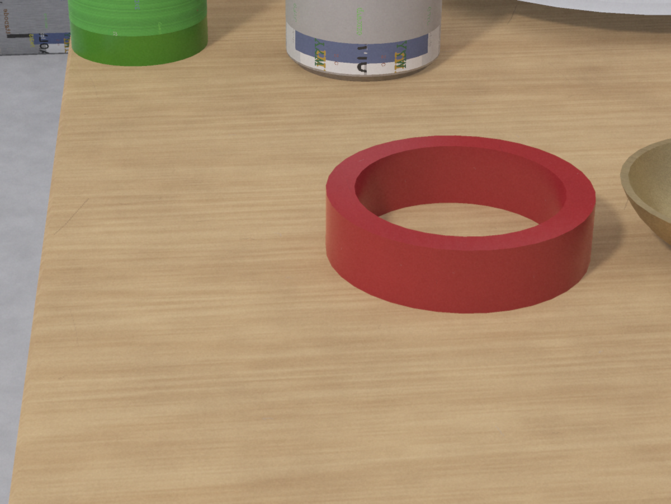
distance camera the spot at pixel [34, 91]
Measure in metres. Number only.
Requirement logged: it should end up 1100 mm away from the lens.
2.672
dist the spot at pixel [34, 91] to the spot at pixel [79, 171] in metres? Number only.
2.115
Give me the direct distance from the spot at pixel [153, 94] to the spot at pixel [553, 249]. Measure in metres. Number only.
0.245
